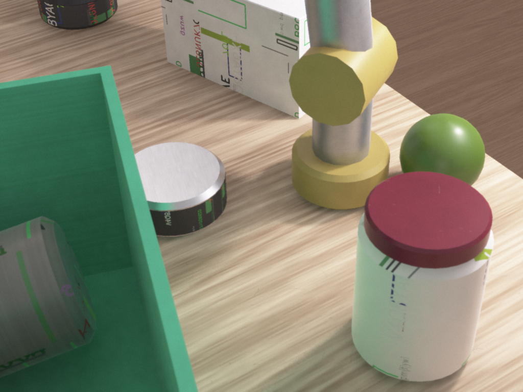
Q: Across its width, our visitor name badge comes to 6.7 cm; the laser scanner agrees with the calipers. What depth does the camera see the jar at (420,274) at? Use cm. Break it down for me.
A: Physical size ≈ 7.9 cm
Edge pixels: (355, 272), (486, 280)
Size in the image = √((486 - 355)² + (280 - 272)²) = 131 px
Focal length ≈ 860 px
Depth = focal length × physical size / size in the image = 860 × 7.9 / 131 = 51.9 cm
